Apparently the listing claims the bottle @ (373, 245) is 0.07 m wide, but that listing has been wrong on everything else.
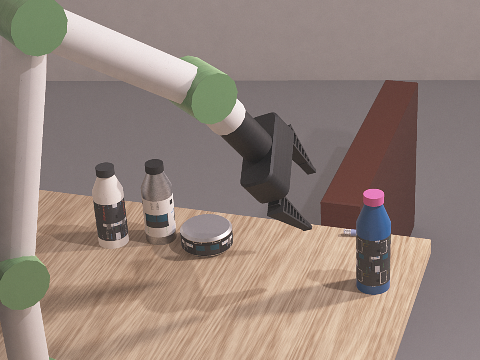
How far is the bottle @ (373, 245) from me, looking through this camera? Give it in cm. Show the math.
Real size ≈ 5.0 cm
Opposite edges: (356, 241), (390, 241)
Apparent size = 390 - 356 = 34 px
Focal length ≈ 1110 px
Distance = focal length × real size / apparent size = 1110 × 5.0 / 34 = 163.2 cm
